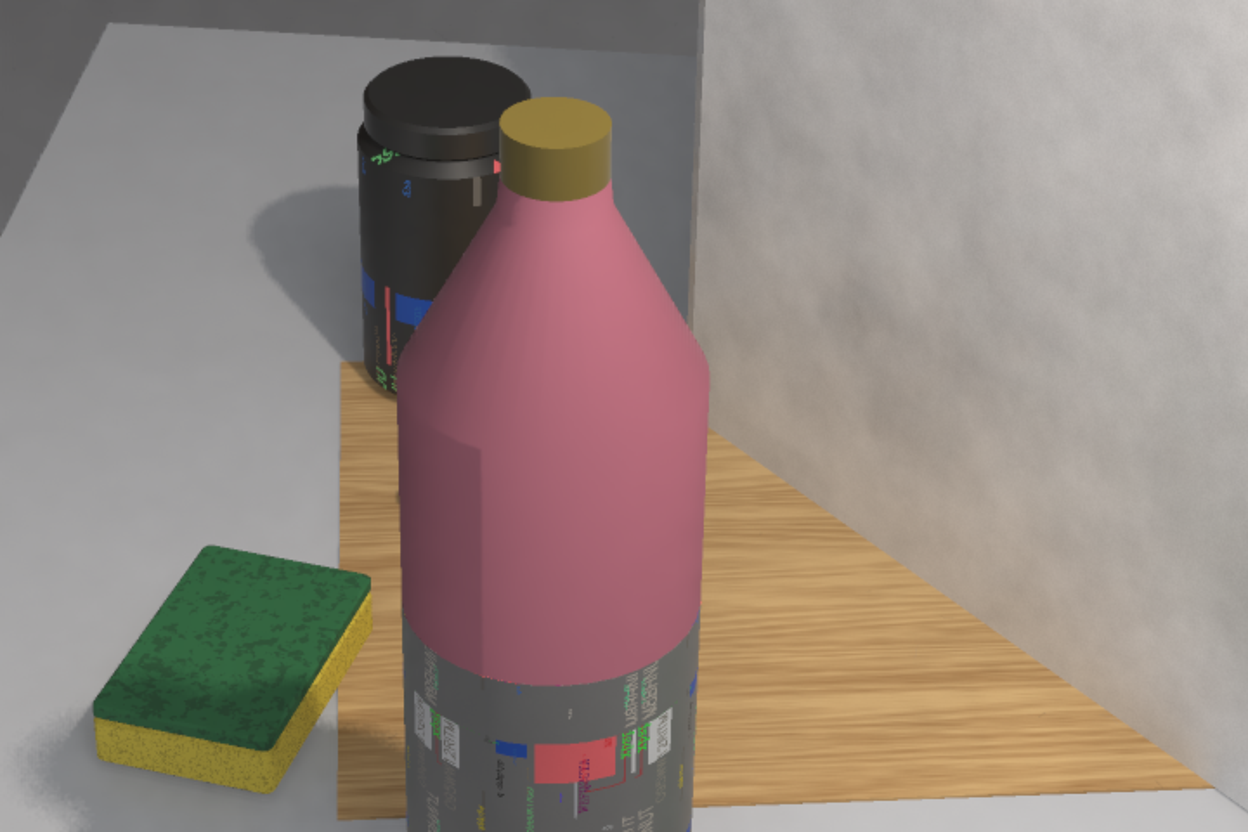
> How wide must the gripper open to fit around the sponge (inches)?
Looks like 2.8 in.
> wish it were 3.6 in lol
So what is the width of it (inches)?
I'd put it at 2.8 in.
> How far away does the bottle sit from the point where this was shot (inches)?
It's about 33 in away.
